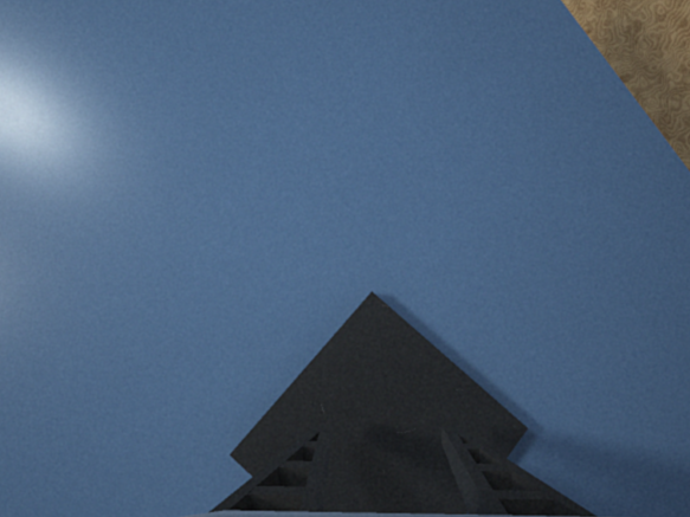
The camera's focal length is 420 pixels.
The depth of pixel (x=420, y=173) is 180 mm.
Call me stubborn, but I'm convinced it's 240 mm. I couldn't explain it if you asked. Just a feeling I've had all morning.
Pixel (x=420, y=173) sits 180 mm from the camera.
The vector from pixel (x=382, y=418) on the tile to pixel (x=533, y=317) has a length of 74 mm.
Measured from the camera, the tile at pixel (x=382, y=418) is 154 mm away.
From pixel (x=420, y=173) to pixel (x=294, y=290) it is 73 mm.
